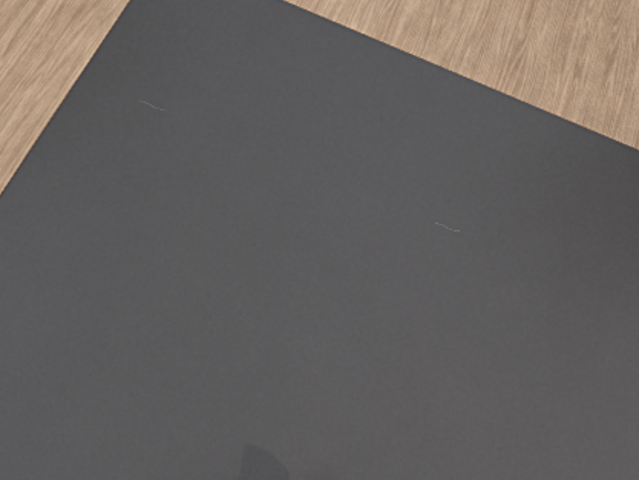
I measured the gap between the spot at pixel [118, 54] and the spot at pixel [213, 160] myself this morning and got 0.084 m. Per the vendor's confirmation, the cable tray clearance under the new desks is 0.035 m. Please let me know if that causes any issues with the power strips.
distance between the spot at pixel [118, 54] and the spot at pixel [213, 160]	0.084 m
